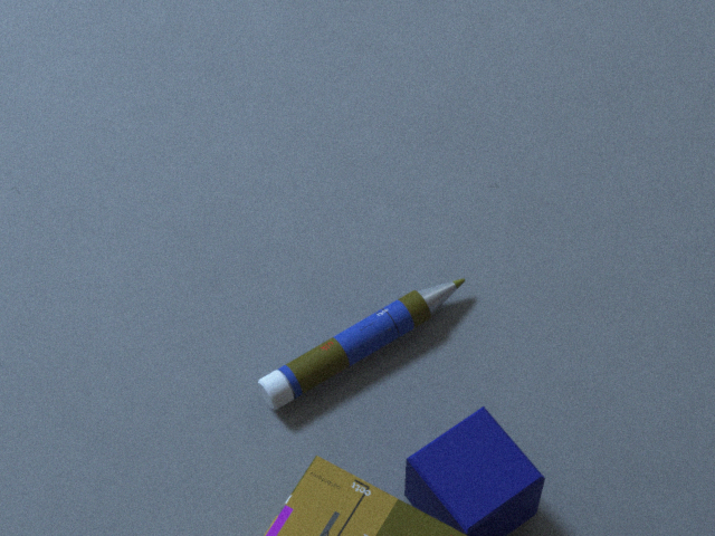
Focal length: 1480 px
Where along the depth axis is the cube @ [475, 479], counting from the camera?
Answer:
0.585 meters
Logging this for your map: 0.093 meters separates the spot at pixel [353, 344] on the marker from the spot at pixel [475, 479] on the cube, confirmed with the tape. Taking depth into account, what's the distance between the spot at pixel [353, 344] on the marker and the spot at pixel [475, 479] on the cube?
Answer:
0.093 meters
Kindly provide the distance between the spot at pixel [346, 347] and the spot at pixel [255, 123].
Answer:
0.142 meters
